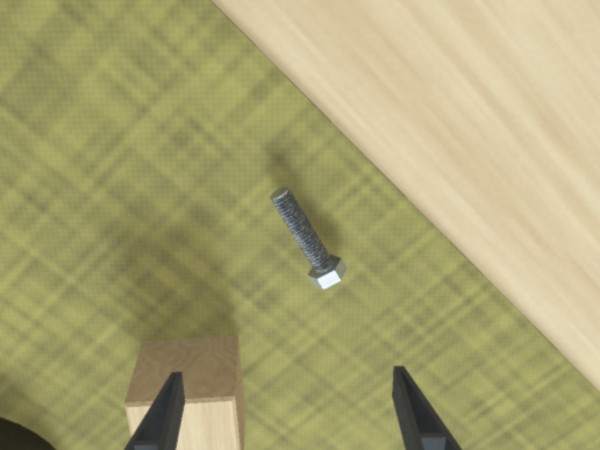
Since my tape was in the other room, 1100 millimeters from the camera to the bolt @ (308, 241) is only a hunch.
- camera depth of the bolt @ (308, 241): 224 millimeters.
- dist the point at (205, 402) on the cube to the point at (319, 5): 139 millimeters.
